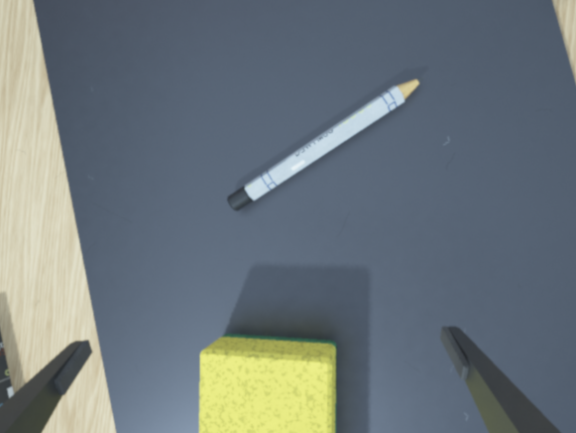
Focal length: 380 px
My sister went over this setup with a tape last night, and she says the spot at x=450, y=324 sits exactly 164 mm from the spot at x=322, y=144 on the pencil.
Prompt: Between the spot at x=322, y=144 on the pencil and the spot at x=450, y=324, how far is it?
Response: 164 mm

